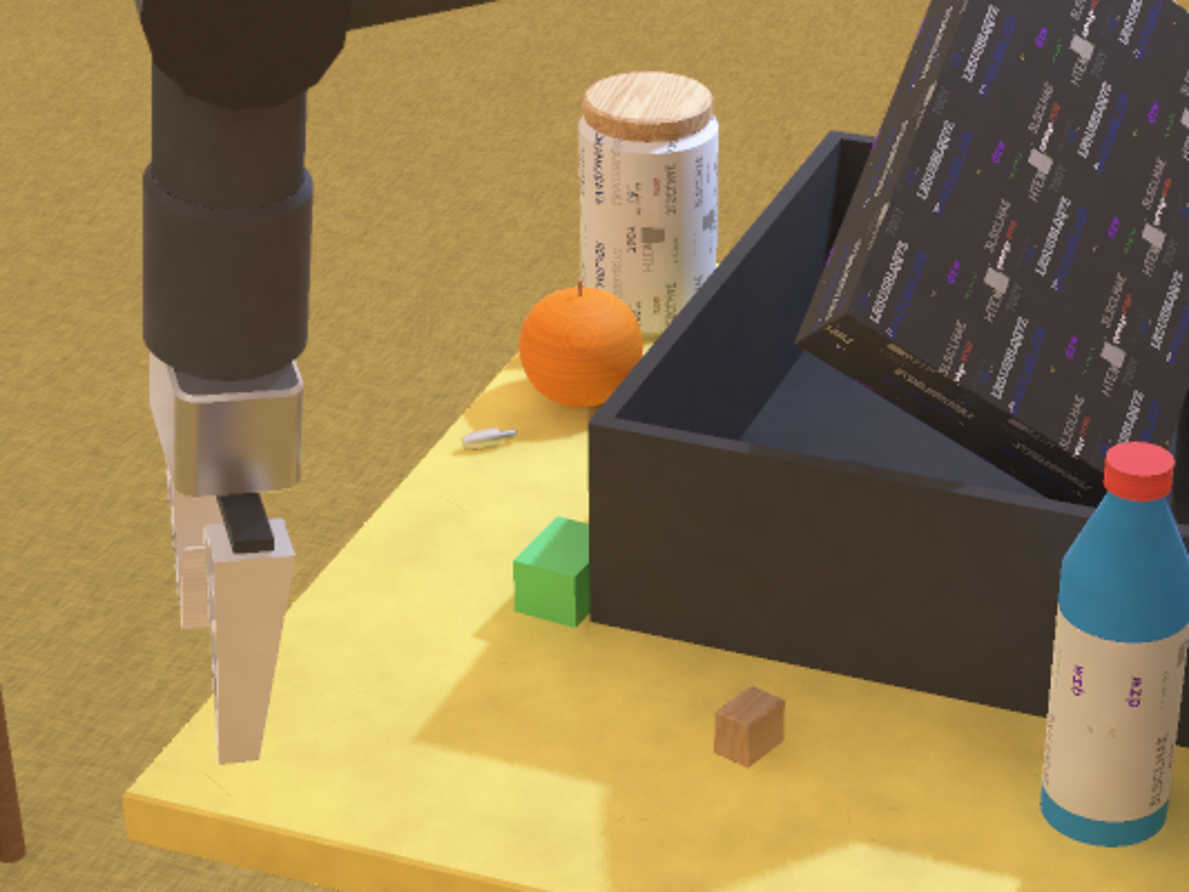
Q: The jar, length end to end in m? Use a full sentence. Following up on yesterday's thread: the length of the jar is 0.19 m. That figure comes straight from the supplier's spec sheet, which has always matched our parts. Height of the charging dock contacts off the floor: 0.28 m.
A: The overall length of the jar works out to 0.19 meters.
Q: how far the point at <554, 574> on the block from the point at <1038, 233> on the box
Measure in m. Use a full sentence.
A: Measured in 3D, the distance from the point at <554, 574> on the block to the point at <1038, 233> on the box is 0.36 meters.
